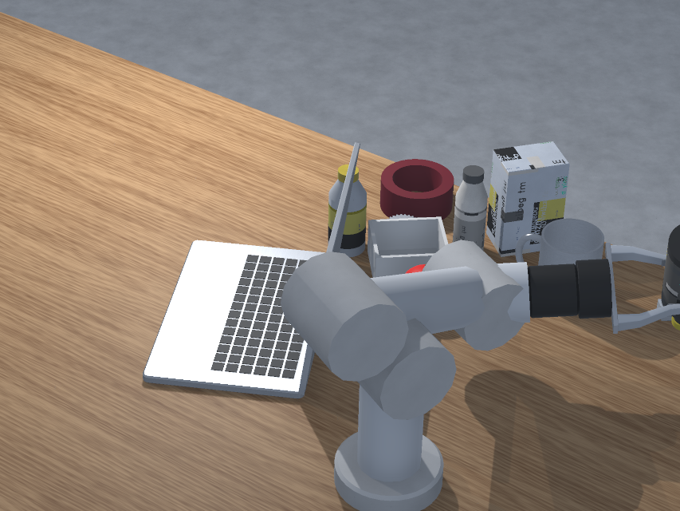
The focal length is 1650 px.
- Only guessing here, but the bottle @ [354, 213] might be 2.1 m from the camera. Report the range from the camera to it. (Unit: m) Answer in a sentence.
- The depth at the bottle @ [354, 213] is 2.37 m.
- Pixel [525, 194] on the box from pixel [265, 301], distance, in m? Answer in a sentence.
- Taking depth into account, pixel [525, 194] on the box and pixel [265, 301] are 0.4 m apart.
